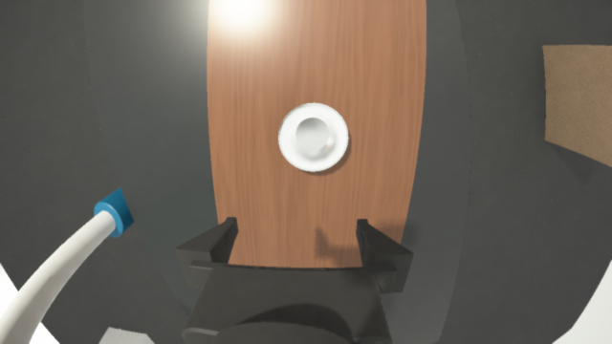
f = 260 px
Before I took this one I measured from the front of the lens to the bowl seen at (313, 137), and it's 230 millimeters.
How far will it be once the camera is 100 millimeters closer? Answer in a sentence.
Going by the figure you gave, it's 130 millimeters.
